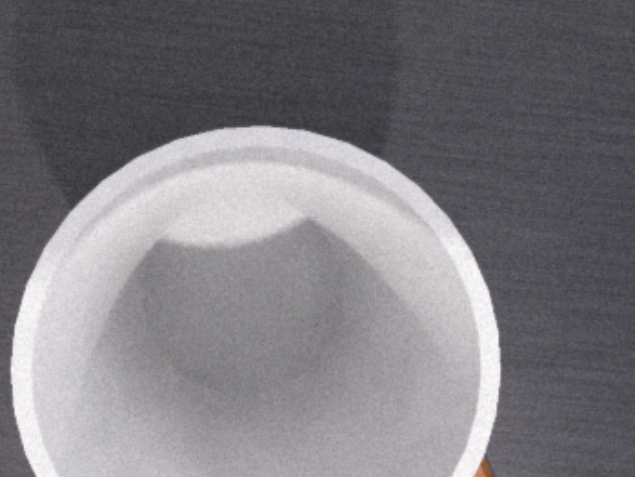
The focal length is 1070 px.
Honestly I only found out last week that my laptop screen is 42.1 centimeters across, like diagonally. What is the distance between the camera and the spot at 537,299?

26.1 centimeters

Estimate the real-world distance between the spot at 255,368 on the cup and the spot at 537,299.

7 centimeters

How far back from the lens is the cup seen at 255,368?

25.2 centimeters

